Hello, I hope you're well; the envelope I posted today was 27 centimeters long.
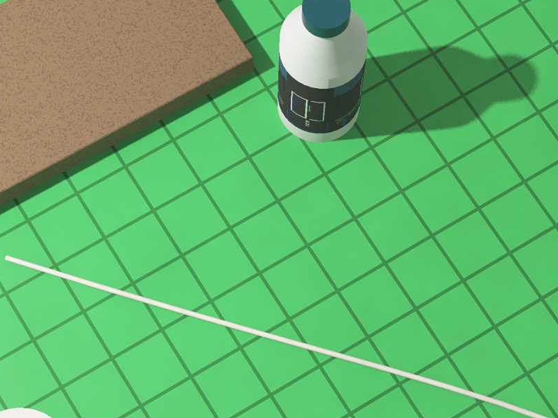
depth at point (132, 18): 127.4 centimeters
